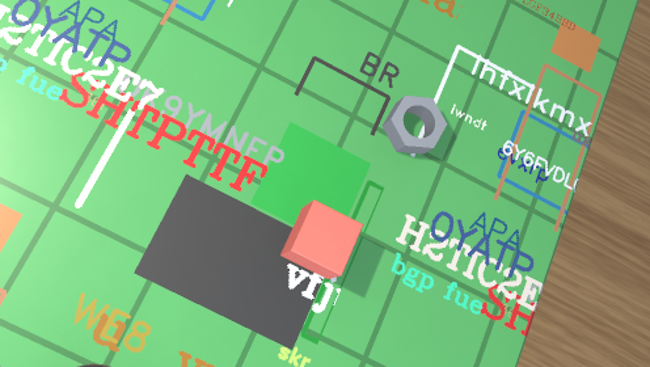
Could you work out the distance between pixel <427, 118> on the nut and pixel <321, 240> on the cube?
approx. 0.091 m
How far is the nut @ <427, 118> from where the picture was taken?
approx. 0.379 m
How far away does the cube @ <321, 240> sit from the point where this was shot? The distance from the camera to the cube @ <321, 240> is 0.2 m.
0.2 m
